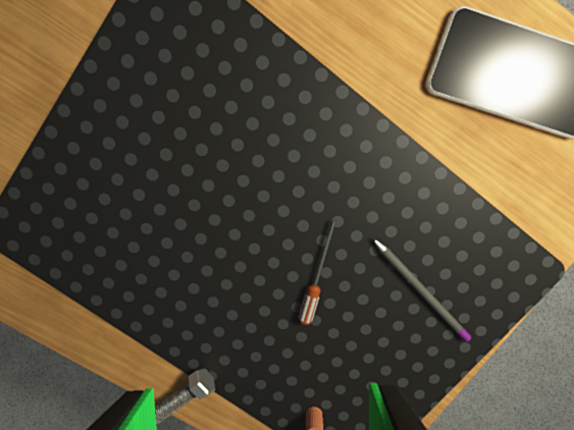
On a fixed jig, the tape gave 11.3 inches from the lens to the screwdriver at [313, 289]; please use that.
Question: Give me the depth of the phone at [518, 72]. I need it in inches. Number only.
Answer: 10

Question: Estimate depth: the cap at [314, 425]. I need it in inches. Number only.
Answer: 11.8

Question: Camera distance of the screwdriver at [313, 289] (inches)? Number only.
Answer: 11.3

